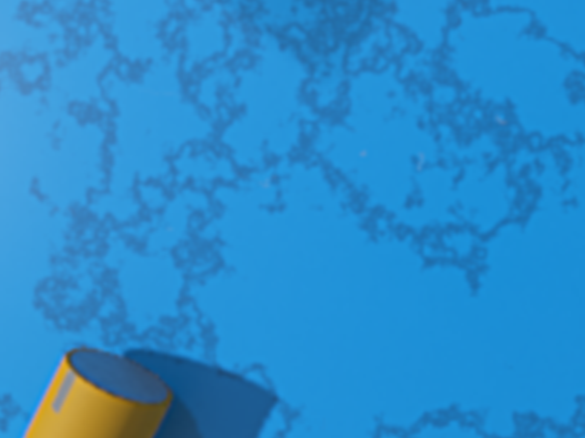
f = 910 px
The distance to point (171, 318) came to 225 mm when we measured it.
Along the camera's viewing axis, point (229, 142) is 220 mm out.
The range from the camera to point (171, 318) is 225 mm.
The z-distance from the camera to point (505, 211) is 208 mm.
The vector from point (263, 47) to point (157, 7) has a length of 25 mm.
